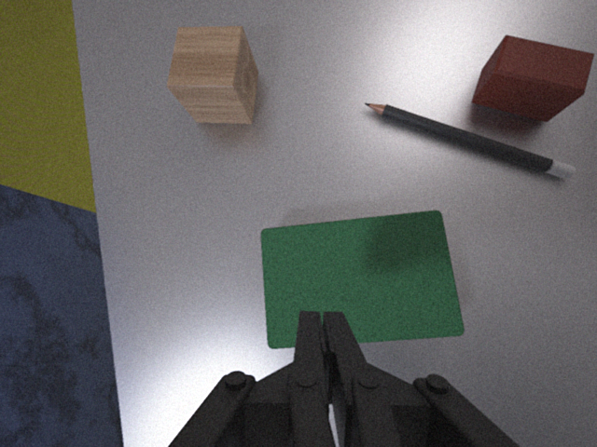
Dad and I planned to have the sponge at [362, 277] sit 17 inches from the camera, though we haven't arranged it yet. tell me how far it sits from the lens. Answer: The camera depth at the sponge at [362, 277] is 6.1 inches.
